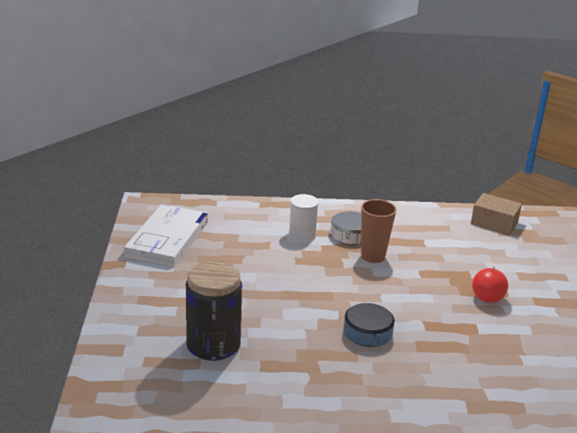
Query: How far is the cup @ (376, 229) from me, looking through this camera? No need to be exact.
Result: 5 feet
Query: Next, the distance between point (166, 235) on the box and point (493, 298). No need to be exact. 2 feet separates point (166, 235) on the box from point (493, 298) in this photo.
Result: 2 feet
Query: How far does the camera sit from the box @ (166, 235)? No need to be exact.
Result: 5 feet
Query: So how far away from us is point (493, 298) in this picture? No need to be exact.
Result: 5 feet
